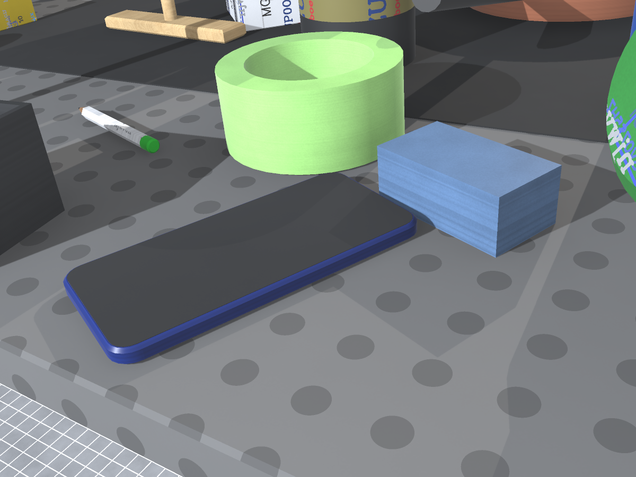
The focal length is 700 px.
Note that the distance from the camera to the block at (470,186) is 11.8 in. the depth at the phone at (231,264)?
Depth: 11.9 in.

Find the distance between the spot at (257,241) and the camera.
Depth: 12.4 in.

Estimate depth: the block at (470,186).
11.8 in, as you mentioned.

